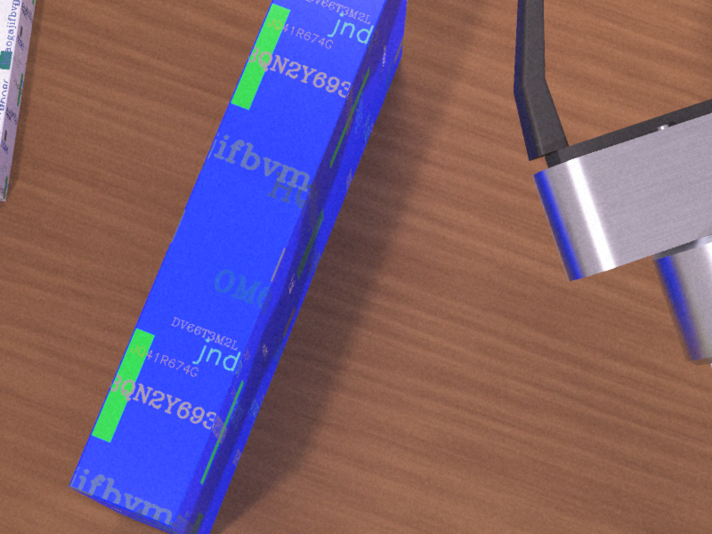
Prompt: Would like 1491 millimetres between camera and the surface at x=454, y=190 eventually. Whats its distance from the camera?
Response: 1091 millimetres

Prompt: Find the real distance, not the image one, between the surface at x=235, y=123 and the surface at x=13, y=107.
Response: 235 millimetres

